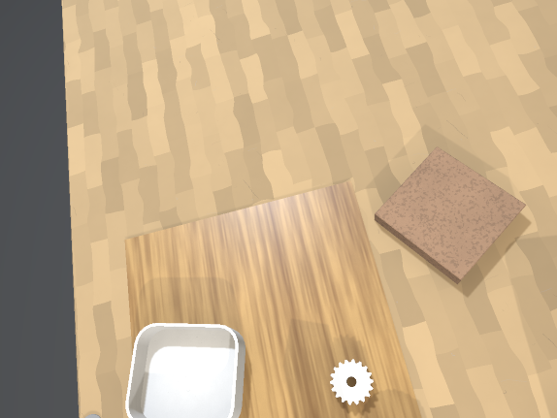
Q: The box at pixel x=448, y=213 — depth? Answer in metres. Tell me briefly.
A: Estimated at 0.45 meters.
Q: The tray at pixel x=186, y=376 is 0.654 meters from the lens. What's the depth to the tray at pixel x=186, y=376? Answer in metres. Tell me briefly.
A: 0.654 meters, as you mentioned.
